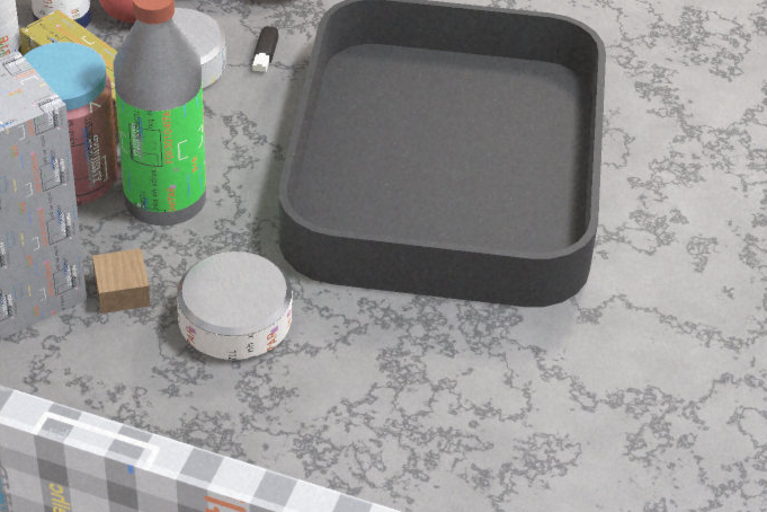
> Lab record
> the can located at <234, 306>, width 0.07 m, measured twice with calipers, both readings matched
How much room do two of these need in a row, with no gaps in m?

0.14

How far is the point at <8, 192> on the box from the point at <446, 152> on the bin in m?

0.34

